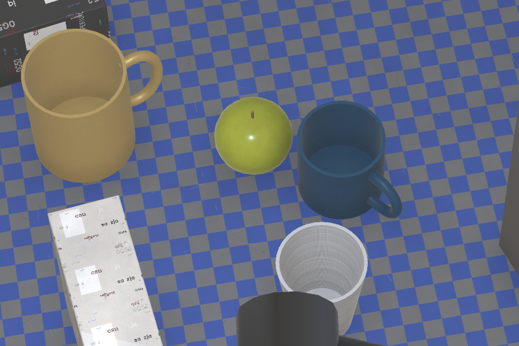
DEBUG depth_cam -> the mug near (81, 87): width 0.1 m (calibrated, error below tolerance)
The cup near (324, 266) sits 1.79 m from the camera.
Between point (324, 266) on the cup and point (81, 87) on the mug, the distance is 0.26 m.
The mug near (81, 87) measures 0.1 m across.
